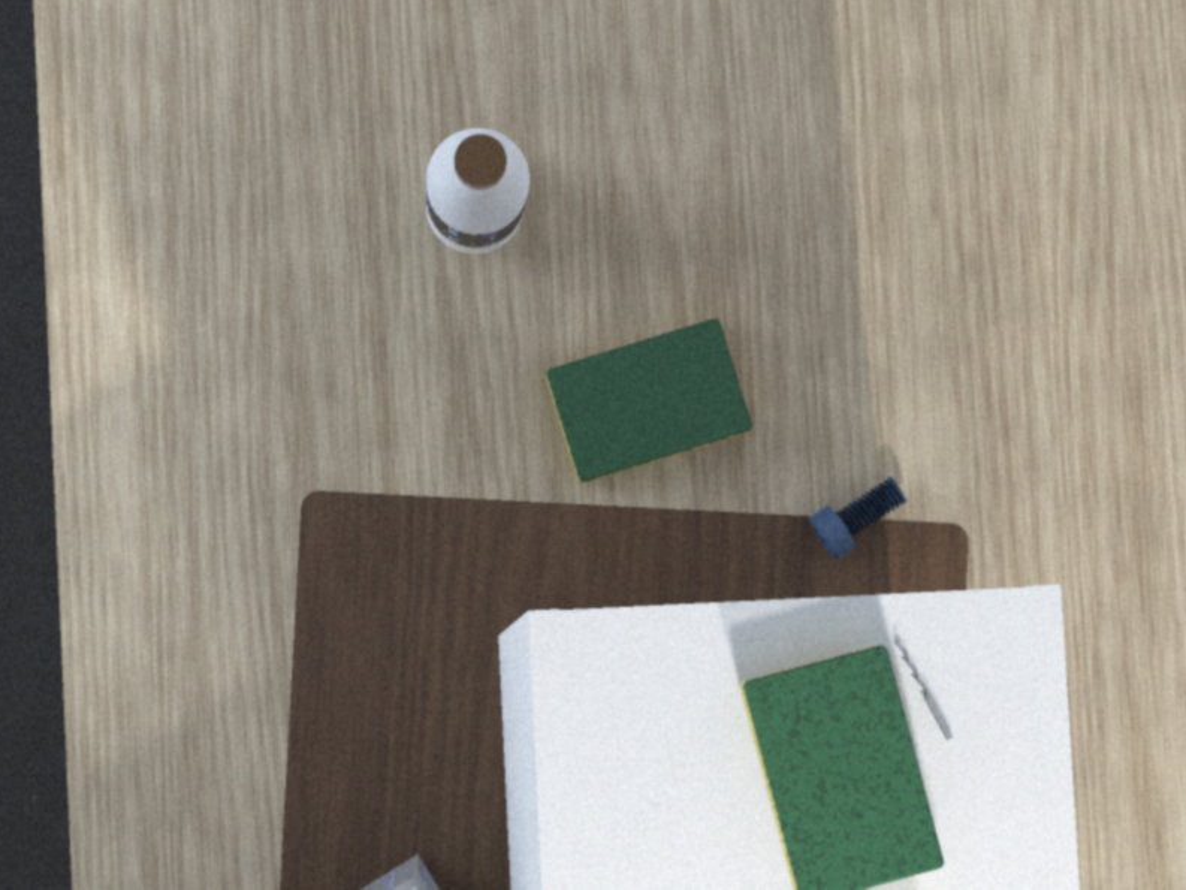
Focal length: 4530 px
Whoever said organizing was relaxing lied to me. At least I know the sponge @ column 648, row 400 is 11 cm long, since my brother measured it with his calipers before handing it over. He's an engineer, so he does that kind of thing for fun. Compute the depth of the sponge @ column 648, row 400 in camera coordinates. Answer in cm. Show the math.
True span ~ 11.0 cm (from the question)
Opposite edges: (561, 427), (735, 374)
Span in pixels = sqrt((735 - 561)**2 + (427 - 374)**2) = 182 px
Distance from the camera = focal length * true span / span in pixels = 4530 * 11.0 / 182 = 273.8 cm
